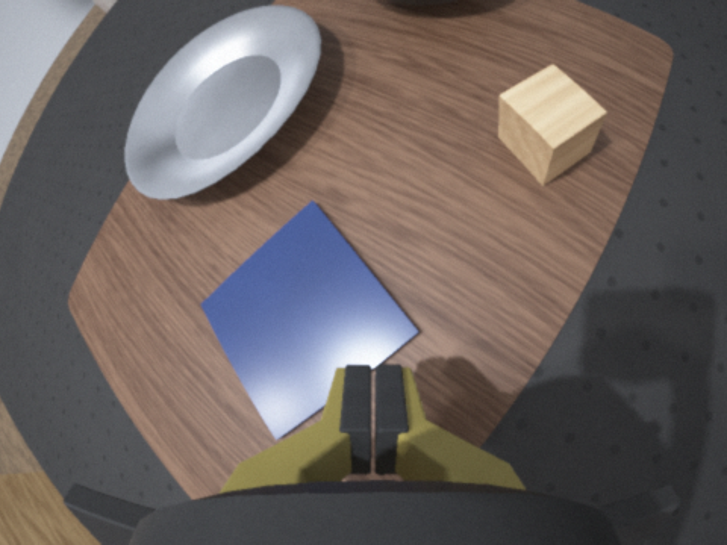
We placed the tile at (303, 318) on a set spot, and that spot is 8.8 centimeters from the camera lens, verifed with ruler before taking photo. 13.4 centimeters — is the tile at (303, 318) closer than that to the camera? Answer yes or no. yes
